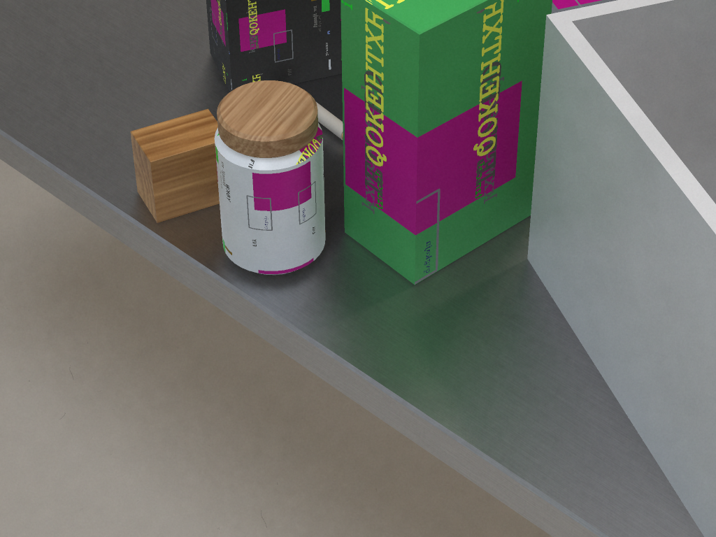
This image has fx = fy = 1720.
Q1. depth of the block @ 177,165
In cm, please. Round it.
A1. About 102 centimetres

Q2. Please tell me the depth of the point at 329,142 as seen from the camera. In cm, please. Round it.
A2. About 110 centimetres

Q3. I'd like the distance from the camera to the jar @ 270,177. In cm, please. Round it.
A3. About 95 centimetres

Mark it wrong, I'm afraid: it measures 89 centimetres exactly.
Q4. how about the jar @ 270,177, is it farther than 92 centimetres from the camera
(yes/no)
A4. No

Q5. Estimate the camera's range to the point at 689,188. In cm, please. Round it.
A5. About 74 centimetres

